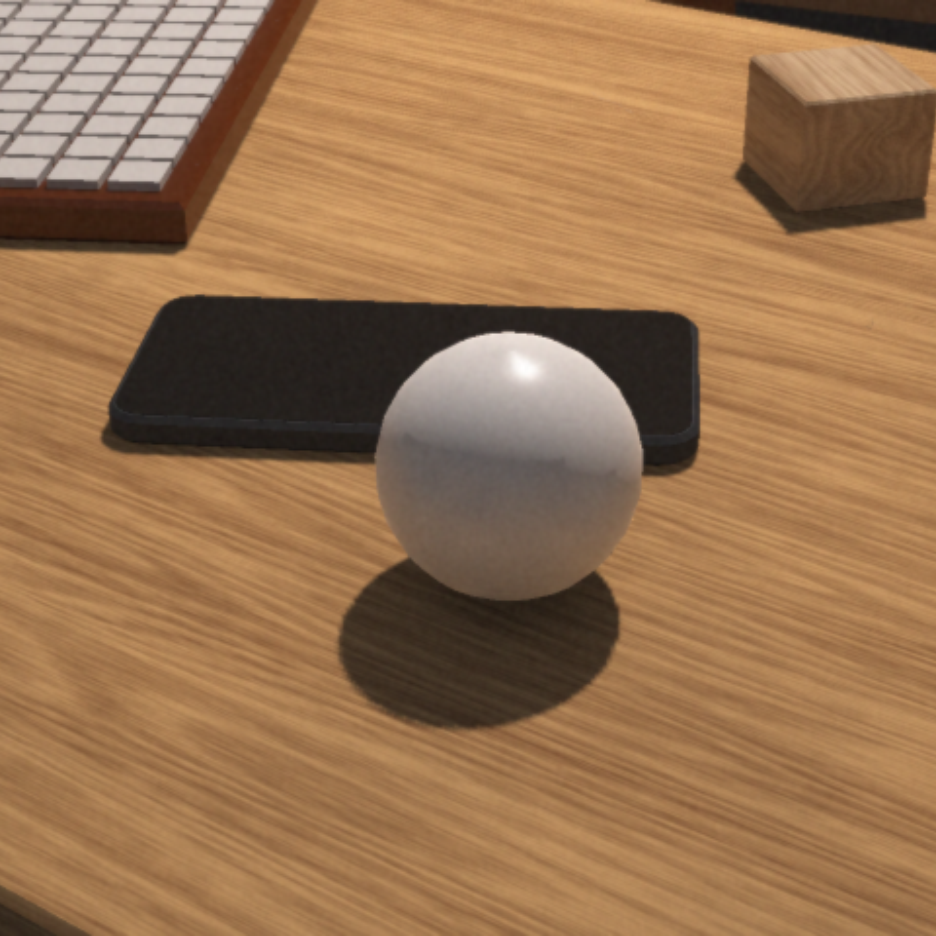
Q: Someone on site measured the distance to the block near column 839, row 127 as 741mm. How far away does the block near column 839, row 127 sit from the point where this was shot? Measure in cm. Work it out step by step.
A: Distance from the camera ≈ 74.1 cm (as stated)
So the depth is 74.1 cm.
